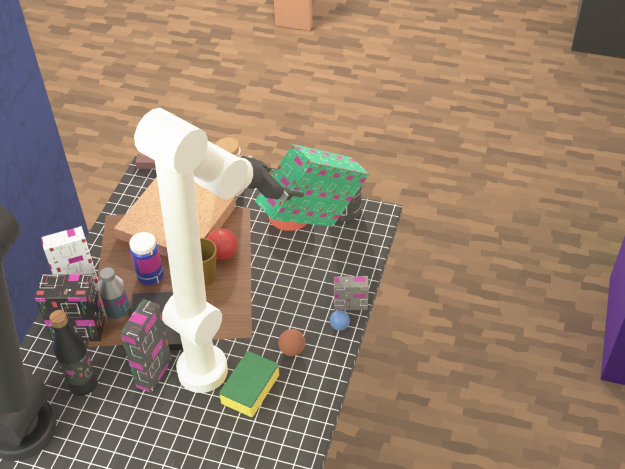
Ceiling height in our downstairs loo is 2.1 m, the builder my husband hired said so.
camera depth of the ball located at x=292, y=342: 1.9 m
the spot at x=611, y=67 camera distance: 3.6 m
